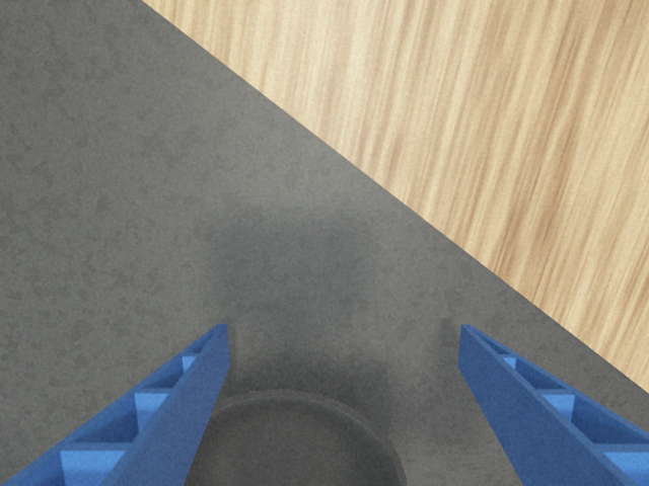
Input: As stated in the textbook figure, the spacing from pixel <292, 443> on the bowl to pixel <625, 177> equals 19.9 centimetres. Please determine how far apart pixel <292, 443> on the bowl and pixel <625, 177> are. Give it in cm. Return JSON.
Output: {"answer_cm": 19.9}
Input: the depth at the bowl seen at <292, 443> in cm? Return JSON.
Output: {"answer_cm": 19.8}
